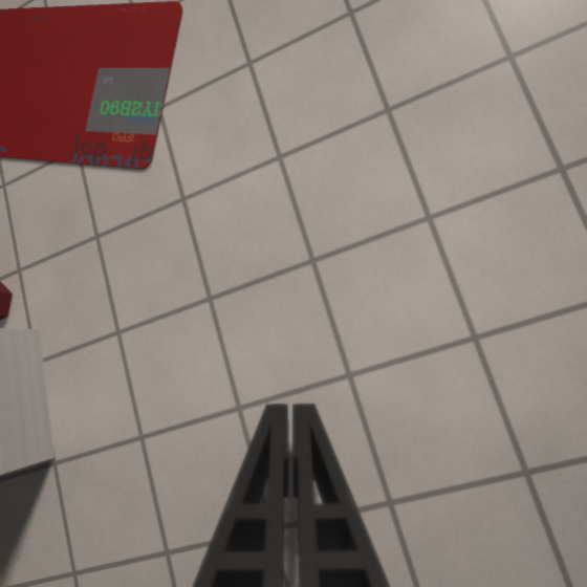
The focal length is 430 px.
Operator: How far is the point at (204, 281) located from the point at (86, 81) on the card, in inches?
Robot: 3.2 inches
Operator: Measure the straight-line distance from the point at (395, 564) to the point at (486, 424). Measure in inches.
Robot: 1.5 inches
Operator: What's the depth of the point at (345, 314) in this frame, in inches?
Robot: 4.4 inches
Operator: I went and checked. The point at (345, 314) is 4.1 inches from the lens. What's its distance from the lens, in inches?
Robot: 4.1 inches
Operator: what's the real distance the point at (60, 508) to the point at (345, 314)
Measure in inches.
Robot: 3.8 inches
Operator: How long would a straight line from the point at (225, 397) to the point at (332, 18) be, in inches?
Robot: 4 inches
